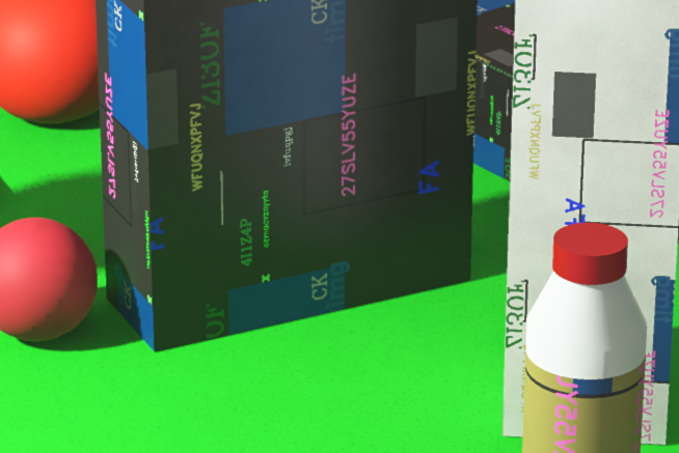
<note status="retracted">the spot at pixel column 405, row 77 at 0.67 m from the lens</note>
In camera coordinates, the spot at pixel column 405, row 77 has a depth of 1.35 m.
